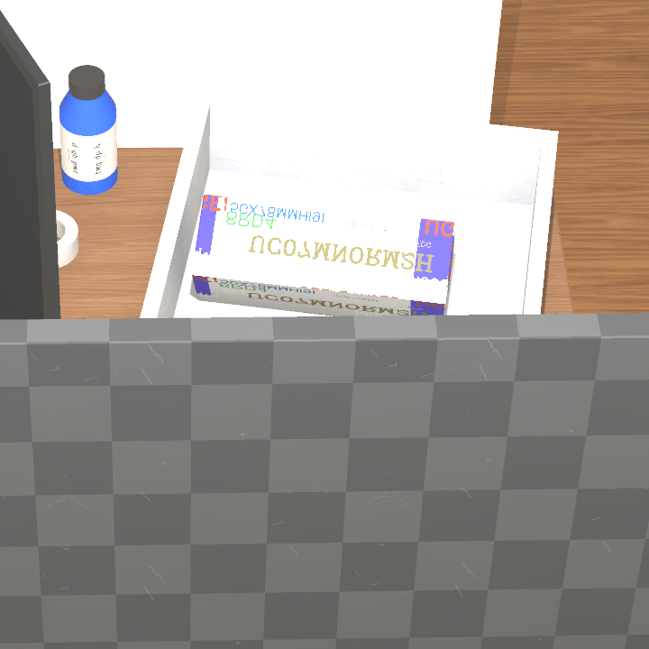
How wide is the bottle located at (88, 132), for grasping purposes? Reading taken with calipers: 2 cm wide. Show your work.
Actual size = 2.0 cm (as stated)
So the width is 2.0 cm.
